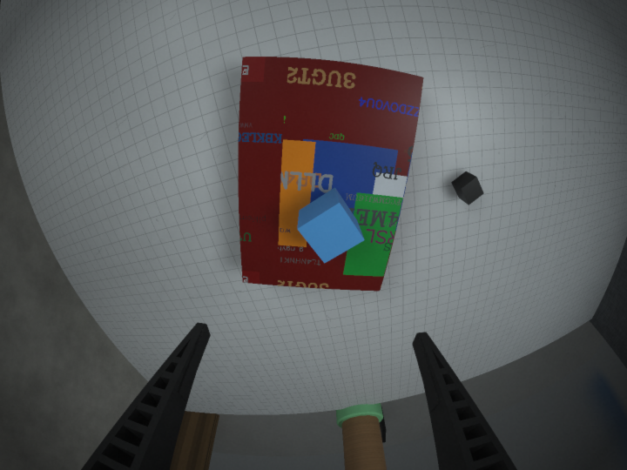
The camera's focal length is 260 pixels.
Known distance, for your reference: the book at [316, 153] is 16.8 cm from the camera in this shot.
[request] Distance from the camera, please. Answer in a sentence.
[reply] The depth is 16.8 cm.
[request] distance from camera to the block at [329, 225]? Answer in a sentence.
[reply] That's 15.9 cm.
